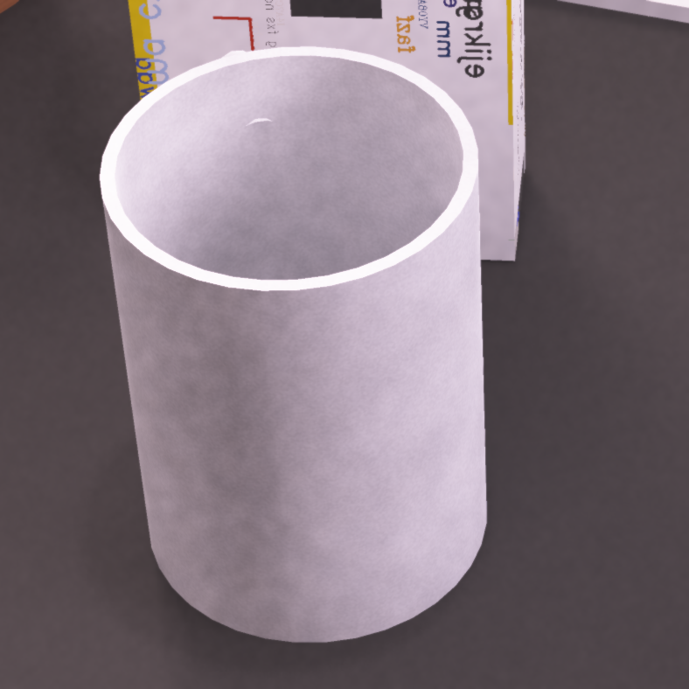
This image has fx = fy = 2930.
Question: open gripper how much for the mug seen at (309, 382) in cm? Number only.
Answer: 7.6

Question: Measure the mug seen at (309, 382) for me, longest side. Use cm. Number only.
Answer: 13.1

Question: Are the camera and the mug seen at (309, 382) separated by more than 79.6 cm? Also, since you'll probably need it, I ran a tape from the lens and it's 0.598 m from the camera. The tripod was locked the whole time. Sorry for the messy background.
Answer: No.

